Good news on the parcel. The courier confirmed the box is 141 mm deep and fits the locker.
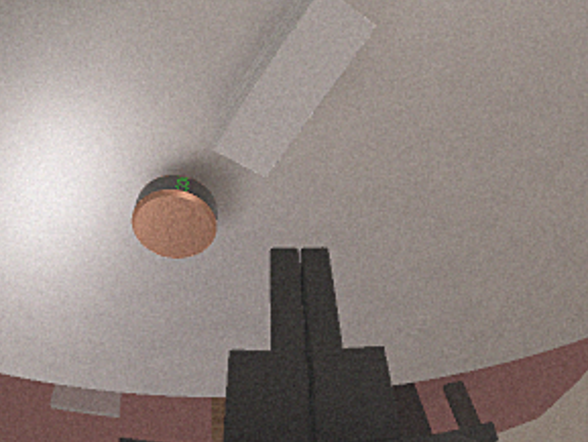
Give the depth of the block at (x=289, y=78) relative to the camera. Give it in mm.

271

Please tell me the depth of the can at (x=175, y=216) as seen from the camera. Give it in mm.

359

